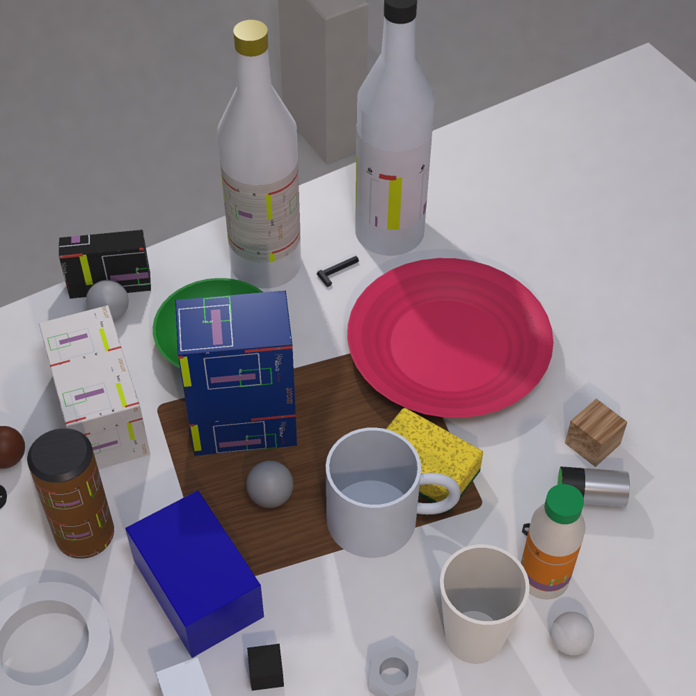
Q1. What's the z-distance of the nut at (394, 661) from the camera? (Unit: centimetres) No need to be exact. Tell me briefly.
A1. 102 cm or so.

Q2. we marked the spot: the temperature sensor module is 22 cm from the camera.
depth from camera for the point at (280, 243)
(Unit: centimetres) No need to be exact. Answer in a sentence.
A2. Its depth is about 125 cm.

